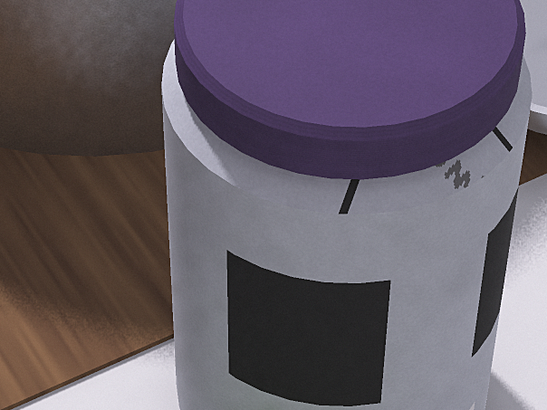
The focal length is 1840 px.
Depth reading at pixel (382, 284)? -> 39.7cm
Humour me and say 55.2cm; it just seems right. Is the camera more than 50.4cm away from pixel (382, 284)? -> no
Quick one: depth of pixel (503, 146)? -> 39.2cm
